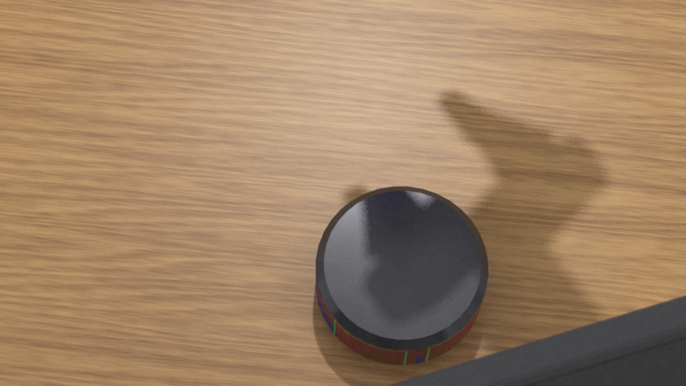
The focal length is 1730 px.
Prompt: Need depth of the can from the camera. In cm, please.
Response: around 84.4 cm

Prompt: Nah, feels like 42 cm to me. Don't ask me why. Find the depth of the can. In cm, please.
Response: around 84.4 cm

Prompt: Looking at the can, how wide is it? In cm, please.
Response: around 8.4 cm

